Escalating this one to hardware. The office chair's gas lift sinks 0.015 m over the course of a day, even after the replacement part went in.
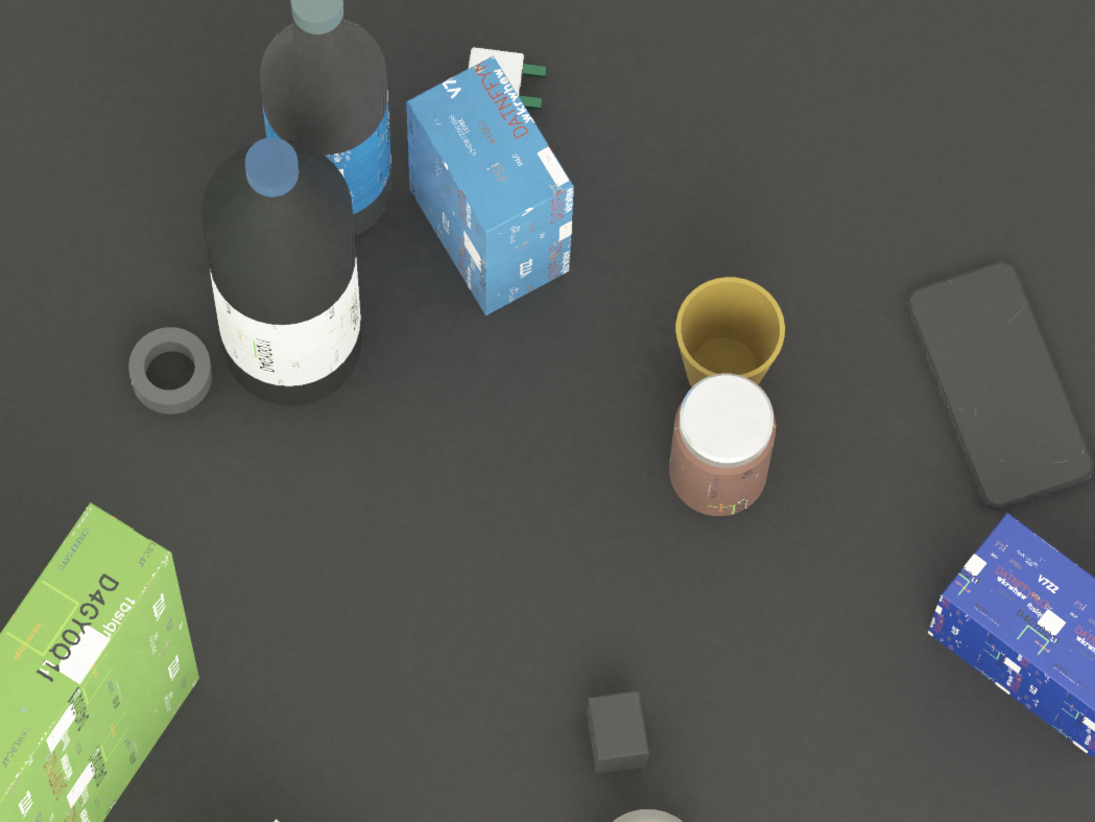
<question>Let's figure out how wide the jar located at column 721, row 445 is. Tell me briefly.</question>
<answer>About 0.06 m.</answer>
